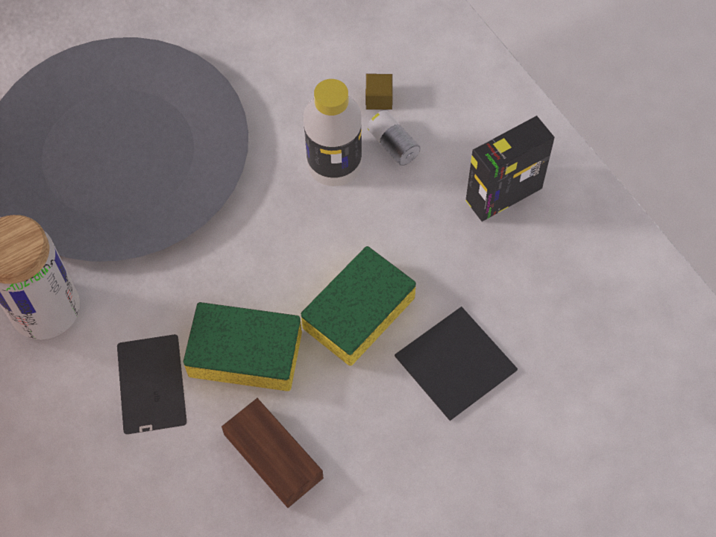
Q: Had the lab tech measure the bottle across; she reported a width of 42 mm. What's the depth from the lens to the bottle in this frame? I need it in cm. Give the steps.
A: Actual span = 4.2 cm (your figure)
Edges: (304, 132), (361, 132)
Span in pixels = 361 - 304 = 57 px
Focal length: about 1200 px
Depth = focal length * actual span / span in pixels = 1200 * 4.2 / 57 = 88.4 cm
